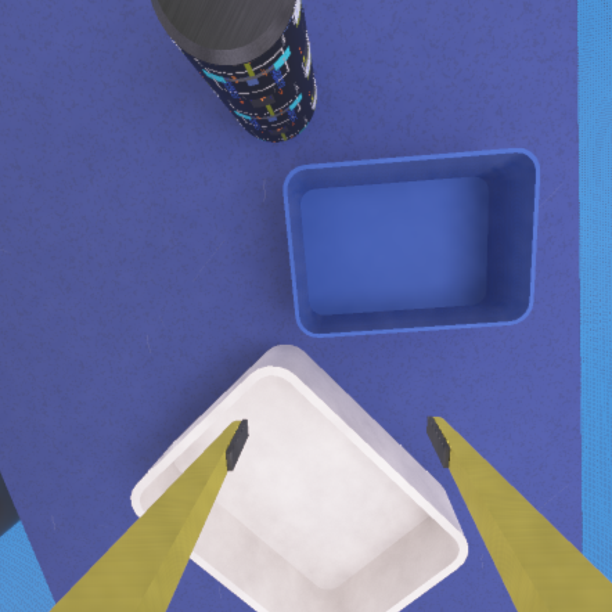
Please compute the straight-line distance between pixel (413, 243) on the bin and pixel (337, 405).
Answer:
The Euclidean distance from pixel (413, 243) on the bin to pixel (337, 405) measures 146 mm.
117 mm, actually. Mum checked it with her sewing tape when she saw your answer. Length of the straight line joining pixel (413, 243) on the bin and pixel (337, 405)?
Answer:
As the crow flies, pixel (413, 243) on the bin to pixel (337, 405) is 117 mm.
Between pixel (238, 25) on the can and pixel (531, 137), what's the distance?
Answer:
Measured point to point, pixel (238, 25) on the can and pixel (531, 137) are 182 mm apart.
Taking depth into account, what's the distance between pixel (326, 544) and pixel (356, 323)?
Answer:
Taking depth into account, pixel (326, 544) and pixel (356, 323) are 196 mm apart.
